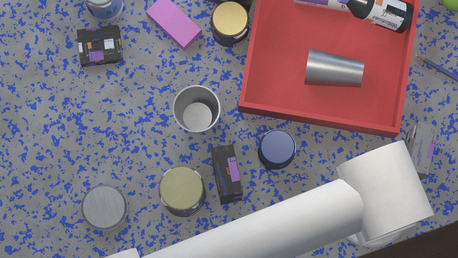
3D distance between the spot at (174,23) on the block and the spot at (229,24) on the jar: 0.12 m
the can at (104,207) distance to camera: 2.43 m
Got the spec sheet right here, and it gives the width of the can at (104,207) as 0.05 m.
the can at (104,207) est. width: 0.05 m
